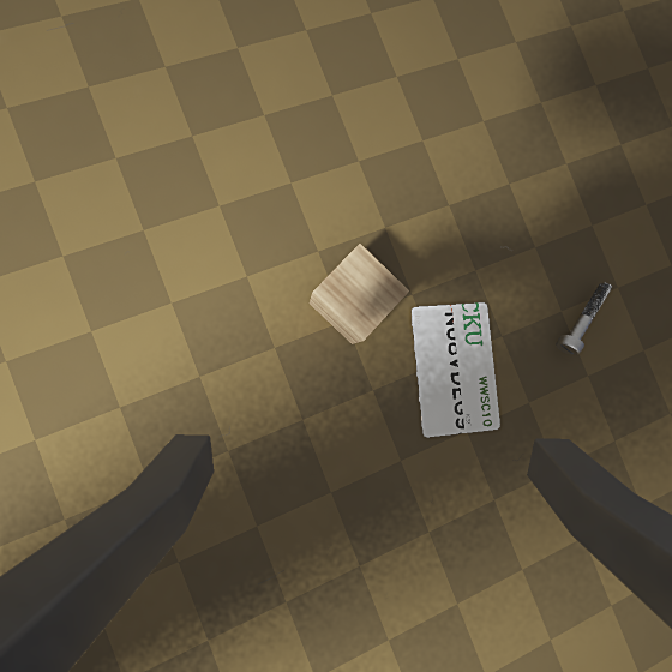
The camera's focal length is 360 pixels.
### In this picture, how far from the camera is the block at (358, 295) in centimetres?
20 cm

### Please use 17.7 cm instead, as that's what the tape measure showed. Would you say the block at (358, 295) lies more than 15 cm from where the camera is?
Yep

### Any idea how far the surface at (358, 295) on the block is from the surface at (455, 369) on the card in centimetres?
8.1 cm

